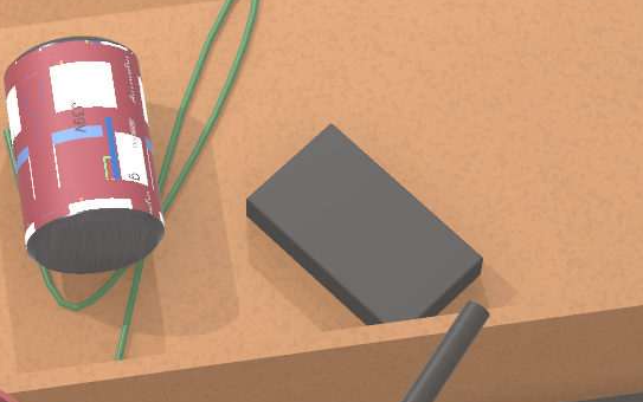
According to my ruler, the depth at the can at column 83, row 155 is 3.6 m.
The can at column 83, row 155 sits 3.6 m from the camera.
